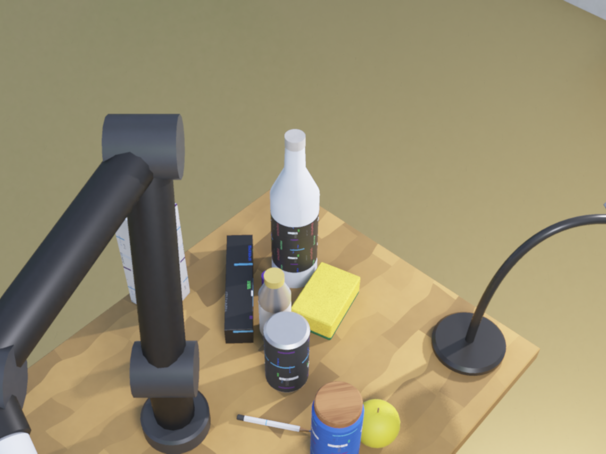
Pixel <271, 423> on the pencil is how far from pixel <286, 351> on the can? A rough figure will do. Straight line: 0.12 metres.
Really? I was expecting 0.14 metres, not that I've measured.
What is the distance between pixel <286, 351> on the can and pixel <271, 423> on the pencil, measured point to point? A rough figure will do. ~0.12 metres
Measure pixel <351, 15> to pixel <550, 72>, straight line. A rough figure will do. Around 0.81 metres, point to point.
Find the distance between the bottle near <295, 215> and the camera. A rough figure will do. That's 1.22 metres.
